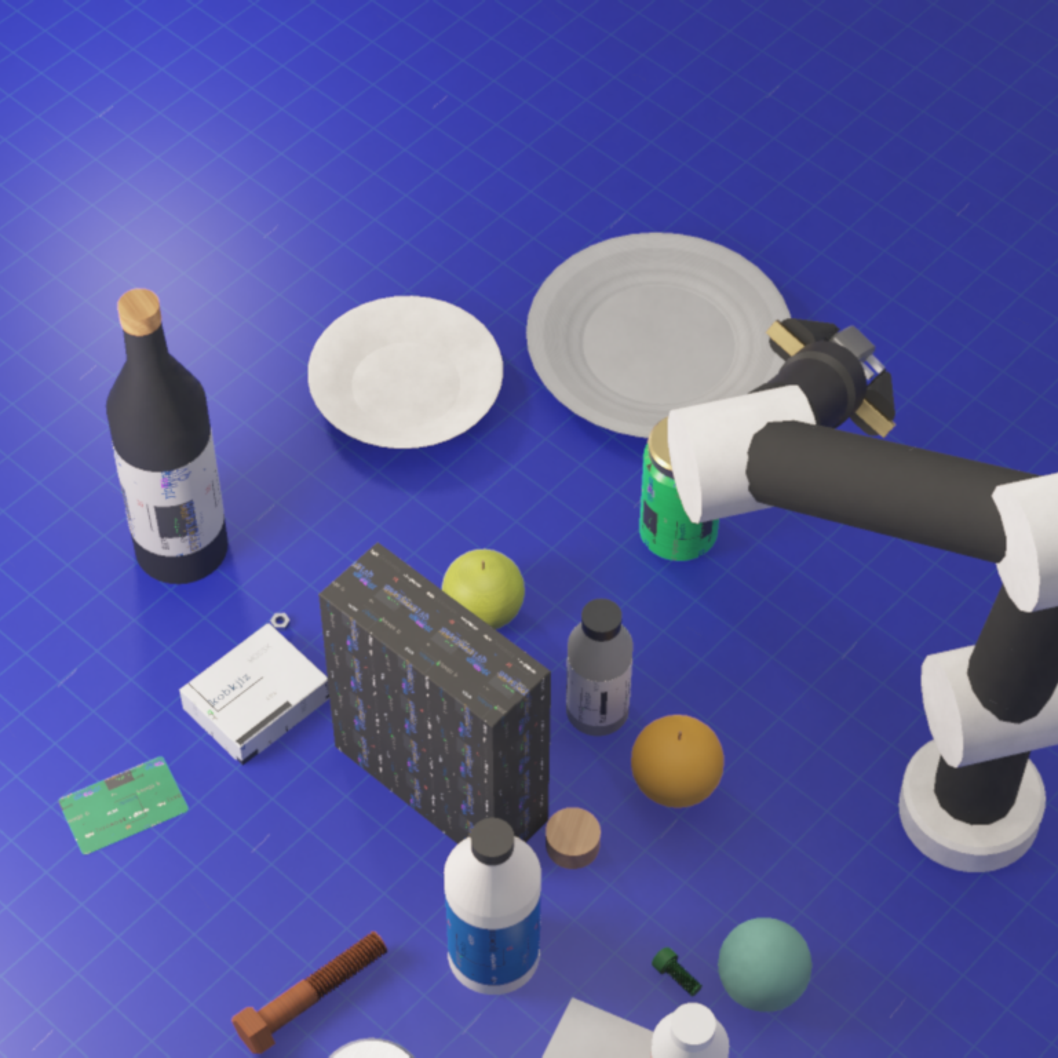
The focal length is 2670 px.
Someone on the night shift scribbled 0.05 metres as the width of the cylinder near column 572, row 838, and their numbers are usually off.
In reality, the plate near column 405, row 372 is 0.16 metres wide.
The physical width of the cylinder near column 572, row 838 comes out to 0.04 metres.
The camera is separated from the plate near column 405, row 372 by 2.26 metres.
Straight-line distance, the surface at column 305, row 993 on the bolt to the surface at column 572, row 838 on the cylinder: 0.23 metres.
